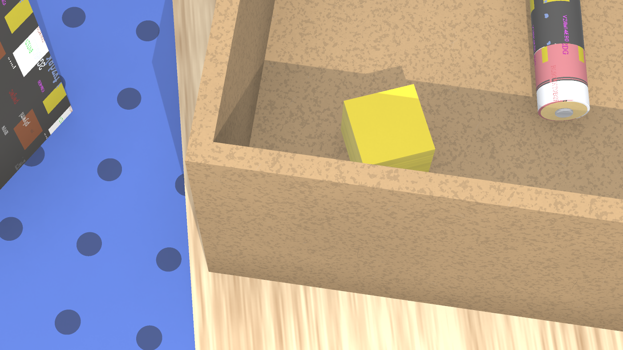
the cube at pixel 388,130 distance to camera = 18.8 inches
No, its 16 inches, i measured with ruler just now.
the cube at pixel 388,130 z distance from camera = 16 inches
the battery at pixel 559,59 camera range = 16.7 inches
